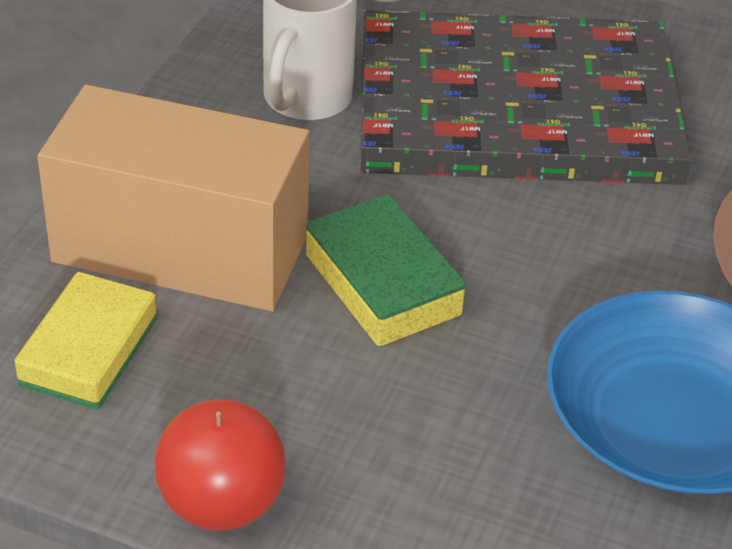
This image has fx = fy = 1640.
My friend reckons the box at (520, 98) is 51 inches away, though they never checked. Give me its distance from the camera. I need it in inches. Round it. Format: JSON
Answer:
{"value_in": 50}
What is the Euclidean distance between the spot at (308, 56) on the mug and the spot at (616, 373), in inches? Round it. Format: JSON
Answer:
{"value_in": 14}
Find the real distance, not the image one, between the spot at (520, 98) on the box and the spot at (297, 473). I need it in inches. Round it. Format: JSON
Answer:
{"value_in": 16}
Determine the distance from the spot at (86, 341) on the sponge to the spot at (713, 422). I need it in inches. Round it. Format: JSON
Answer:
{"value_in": 16}
